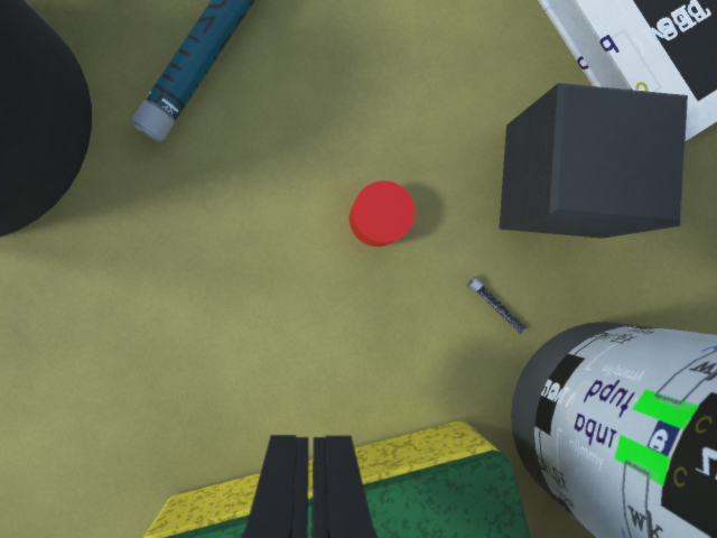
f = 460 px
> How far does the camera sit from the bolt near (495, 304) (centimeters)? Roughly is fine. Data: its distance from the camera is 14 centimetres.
14
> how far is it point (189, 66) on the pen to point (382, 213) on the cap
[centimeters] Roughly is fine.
7
